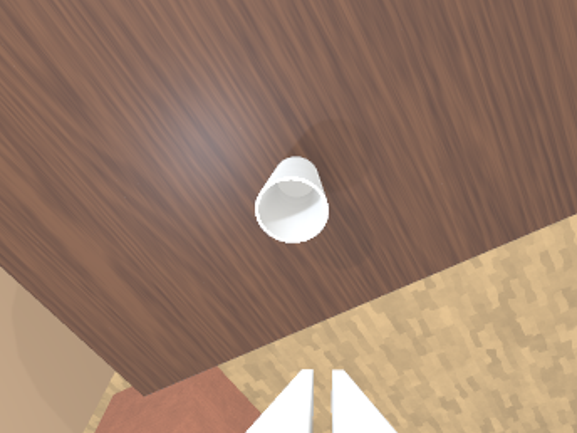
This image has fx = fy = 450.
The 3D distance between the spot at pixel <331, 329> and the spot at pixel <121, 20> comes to 151.7 centimetres.
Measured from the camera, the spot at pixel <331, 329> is 176.7 centimetres away.
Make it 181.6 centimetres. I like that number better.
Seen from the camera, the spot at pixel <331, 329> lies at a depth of 176.7 centimetres.
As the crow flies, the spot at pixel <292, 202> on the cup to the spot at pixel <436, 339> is 150 centimetres.
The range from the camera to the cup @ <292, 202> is 48.5 centimetres.
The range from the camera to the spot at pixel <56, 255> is 55.7 centimetres.
